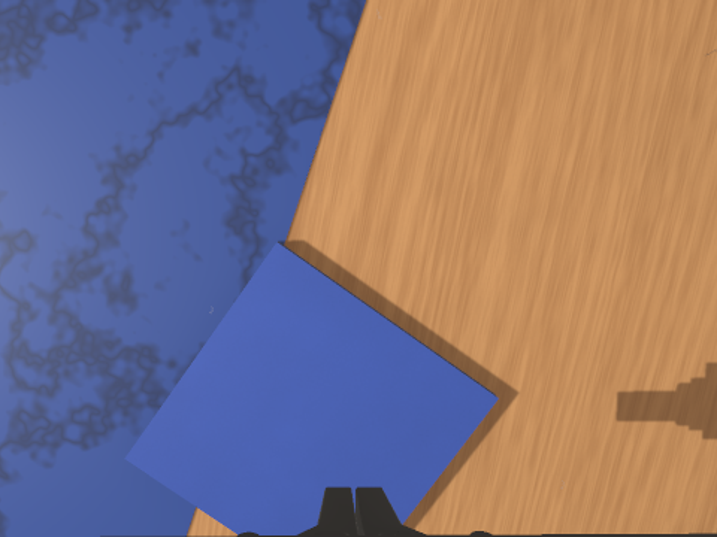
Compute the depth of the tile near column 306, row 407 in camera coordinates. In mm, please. 183 mm.
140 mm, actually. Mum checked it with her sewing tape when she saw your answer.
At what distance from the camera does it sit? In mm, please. 140 mm.
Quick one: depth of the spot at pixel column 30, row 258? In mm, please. 137 mm.
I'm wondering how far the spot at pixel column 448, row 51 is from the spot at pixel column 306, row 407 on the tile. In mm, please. 94 mm.
